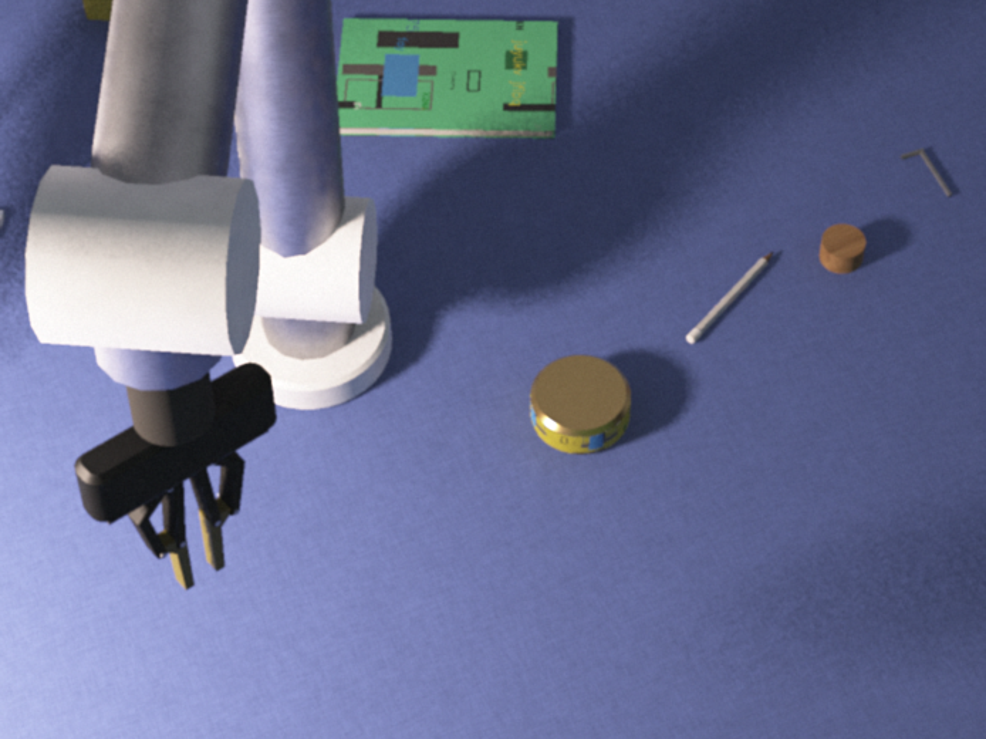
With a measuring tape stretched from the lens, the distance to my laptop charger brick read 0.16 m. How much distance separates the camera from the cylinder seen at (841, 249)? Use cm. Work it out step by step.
Actual span ≈ 3.9 cm
Opposite edges: (820, 249), (864, 249)
Span in pixels = 864 - 820 = 44 px
Focal length ≈ 2240 px
Depth = focal length · actual span / span in pixels = 2240 · 3.9 / 44 = 198.5 cm
